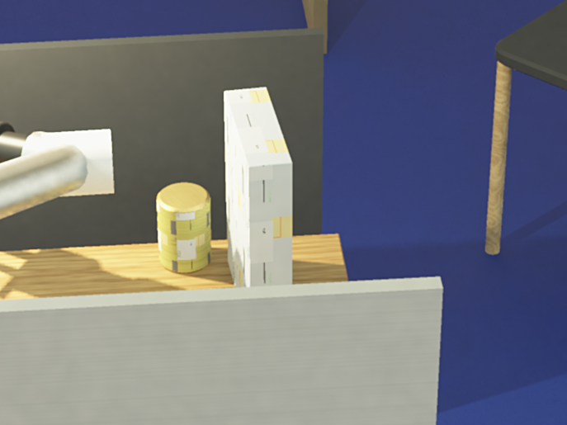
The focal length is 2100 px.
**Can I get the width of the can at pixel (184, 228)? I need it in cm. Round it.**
~7 cm

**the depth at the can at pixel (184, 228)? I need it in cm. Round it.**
~292 cm

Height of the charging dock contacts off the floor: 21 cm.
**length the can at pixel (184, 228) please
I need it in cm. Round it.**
~13 cm

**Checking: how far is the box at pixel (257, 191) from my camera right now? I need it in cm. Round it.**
~269 cm

